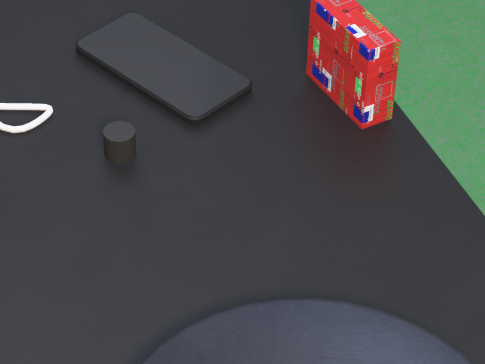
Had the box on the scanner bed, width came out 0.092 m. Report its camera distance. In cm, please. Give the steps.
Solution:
Real size = 9.2 cm (your figure)
Endpoints: (310, 14), (394, 98)
Size in the image = √((394 - 310)² + (98 - 14)²) = 119 px
Focal length ≈ 1390 px
Depth = focal length · real size / size in the image = 1390 · 9.2 / 119 = 107.5 cm
